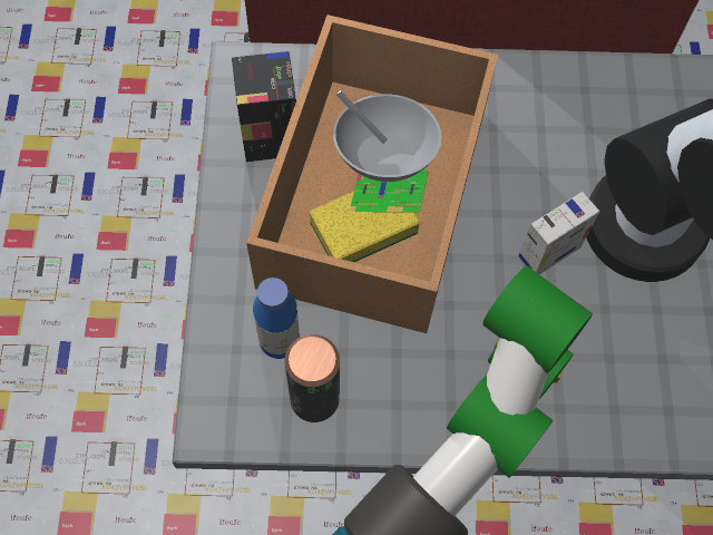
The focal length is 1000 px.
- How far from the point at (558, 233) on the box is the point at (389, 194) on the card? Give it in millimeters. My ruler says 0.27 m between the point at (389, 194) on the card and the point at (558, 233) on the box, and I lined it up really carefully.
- 270 millimetres
